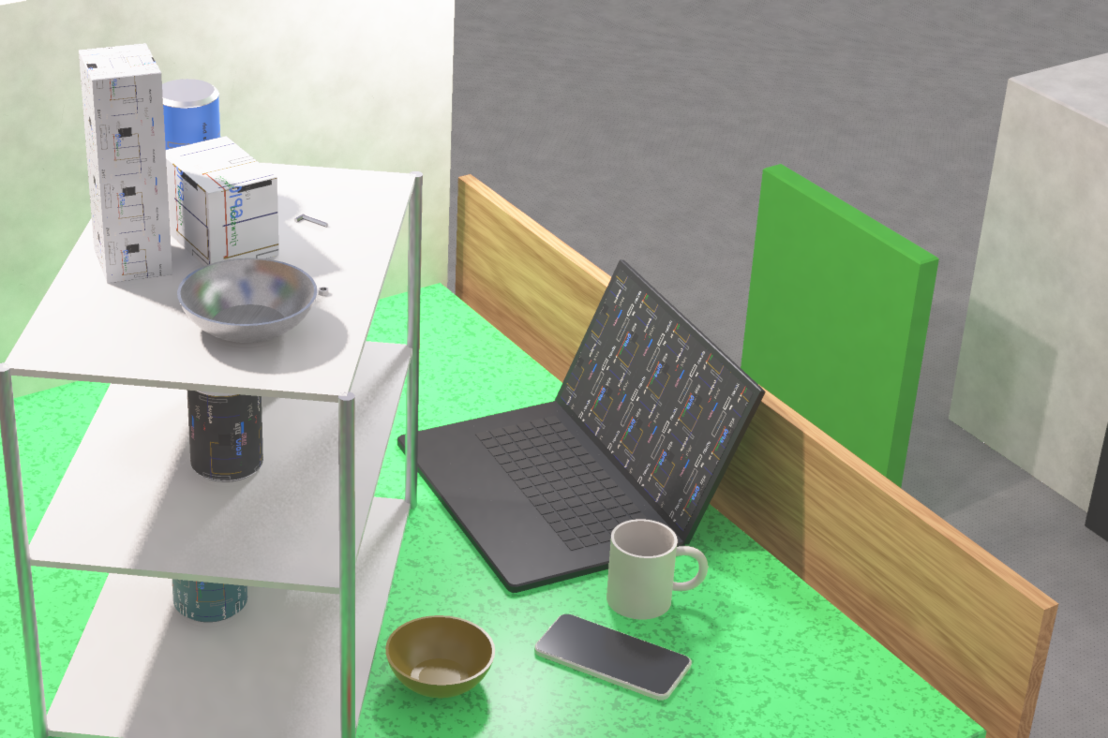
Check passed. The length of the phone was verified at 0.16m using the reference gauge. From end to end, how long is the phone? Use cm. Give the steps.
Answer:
Actual span = 16.0 cm, as given
So the length is 16.0 cm.
